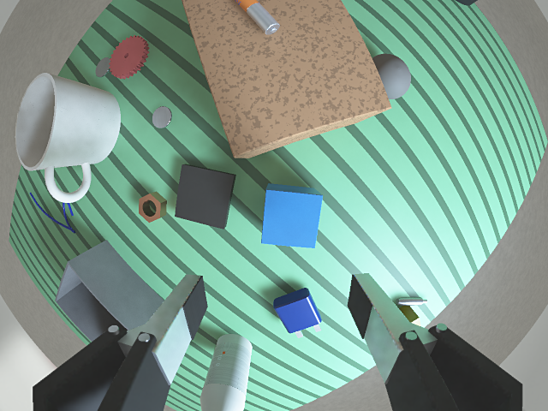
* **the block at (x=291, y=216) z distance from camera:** 6.5 in
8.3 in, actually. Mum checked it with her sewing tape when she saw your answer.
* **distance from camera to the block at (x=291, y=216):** 8.3 in
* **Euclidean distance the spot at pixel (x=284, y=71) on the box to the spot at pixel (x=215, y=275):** 9.9 in
